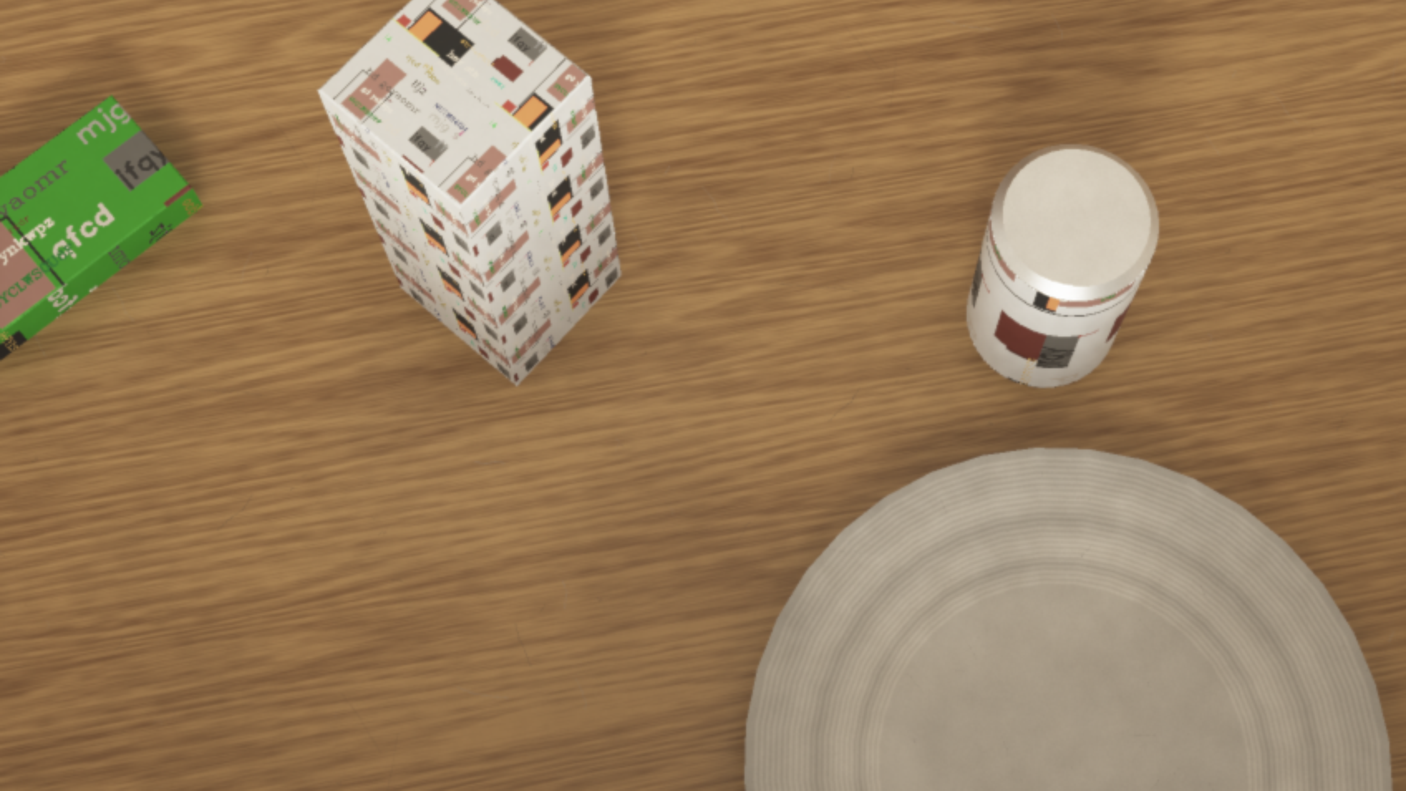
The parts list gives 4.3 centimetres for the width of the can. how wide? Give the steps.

True size ≈ 4.3 cm (your figure)
So the width is 4.3 cm.
